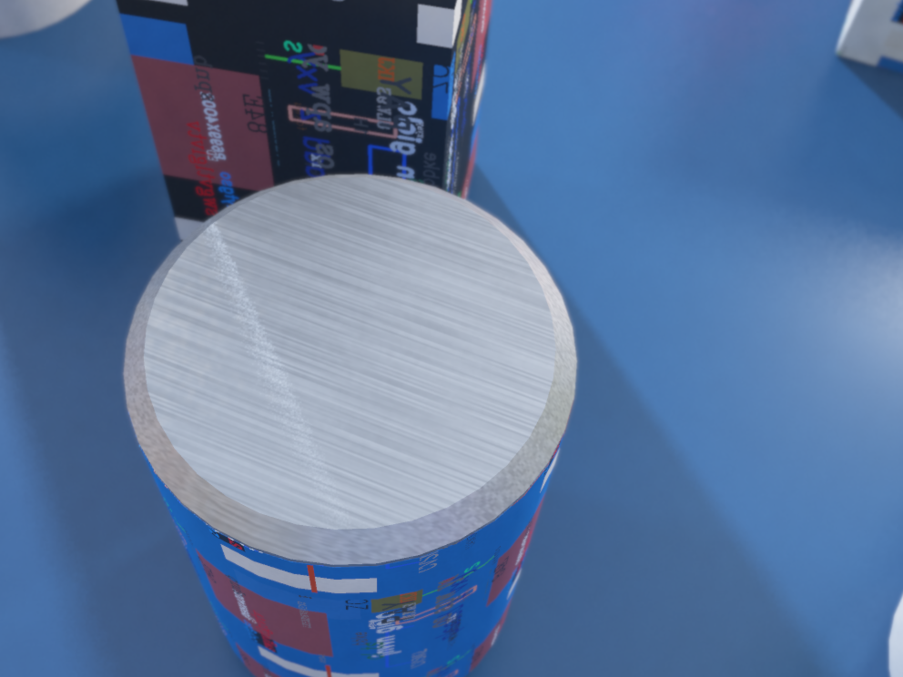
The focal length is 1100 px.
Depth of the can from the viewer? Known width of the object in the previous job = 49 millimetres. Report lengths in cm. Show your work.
Real size ≈ 7.2 cm
Endpoints: (124, 368), (542, 502)
Size in the image = √((542 - 124)² + (502 - 368)²) = 439 px
Distance = focal length × real size / size in the image = 1100 × 7.2 / 439 = 18.0 cm
